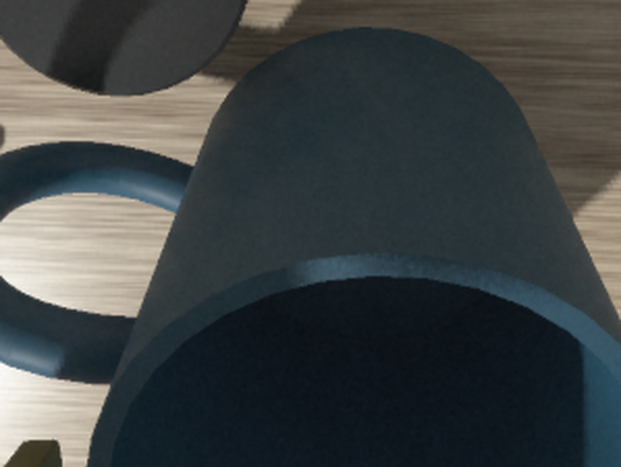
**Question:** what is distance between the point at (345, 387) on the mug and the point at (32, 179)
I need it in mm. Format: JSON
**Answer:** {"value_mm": 81}

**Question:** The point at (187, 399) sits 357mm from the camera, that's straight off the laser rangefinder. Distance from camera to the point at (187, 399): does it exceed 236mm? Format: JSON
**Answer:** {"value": true}

